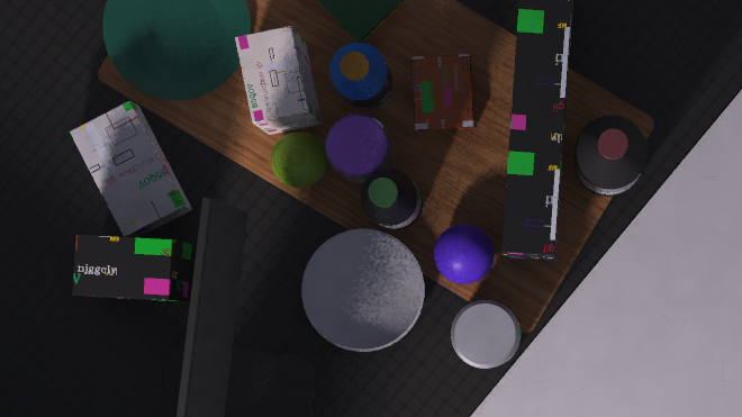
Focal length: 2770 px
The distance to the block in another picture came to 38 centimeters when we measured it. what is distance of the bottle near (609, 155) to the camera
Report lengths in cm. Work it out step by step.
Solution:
True span ≈ 7.5 cm
Opposite edges: (576, 139), (641, 171)
Span in pixels = √((641 − 576)² + (171 − 139)²) = 72 px
Distance = focal length × true span ÷ span in pixels = 2770 × 7.5 ÷ 72 = 288.5 cm
